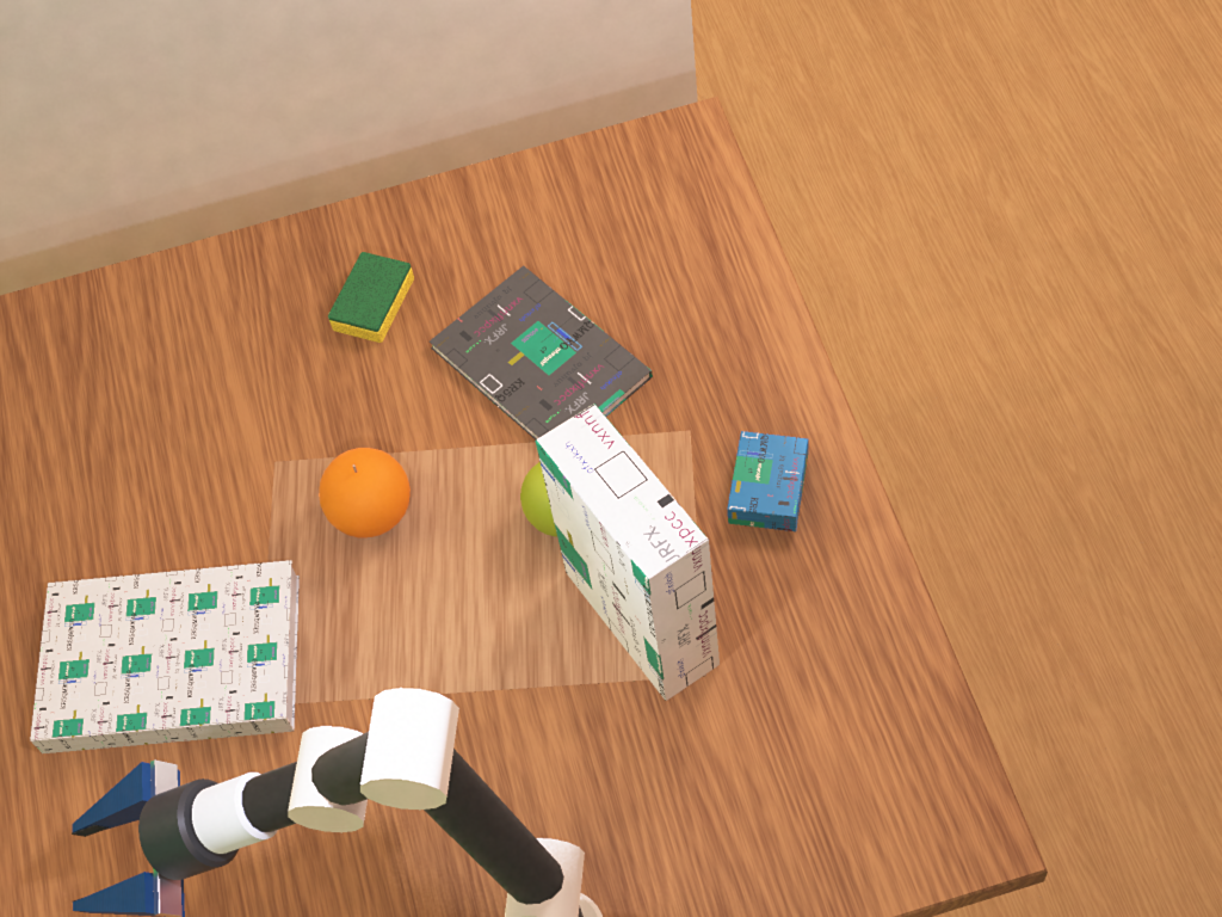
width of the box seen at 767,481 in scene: 0.06 m
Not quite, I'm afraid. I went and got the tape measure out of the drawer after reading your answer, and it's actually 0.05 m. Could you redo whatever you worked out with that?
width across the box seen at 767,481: 0.05 m
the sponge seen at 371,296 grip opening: 0.05 m
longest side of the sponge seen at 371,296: 0.07 m
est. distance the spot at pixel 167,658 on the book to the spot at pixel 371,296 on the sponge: 0.33 m
